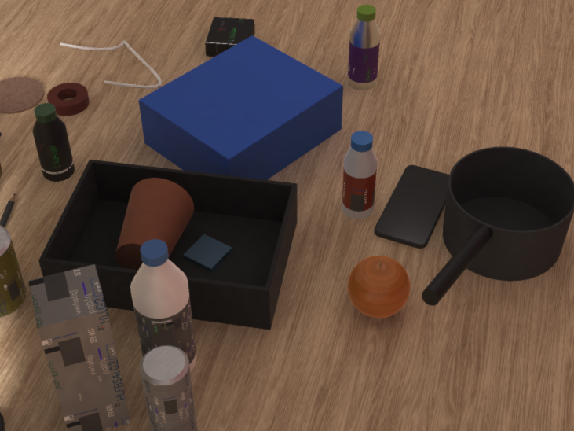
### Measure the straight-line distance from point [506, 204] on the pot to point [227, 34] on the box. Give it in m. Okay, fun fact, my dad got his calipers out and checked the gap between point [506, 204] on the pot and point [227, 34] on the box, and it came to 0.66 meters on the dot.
Taking depth into account, point [506, 204] on the pot and point [227, 34] on the box are 0.66 meters apart.

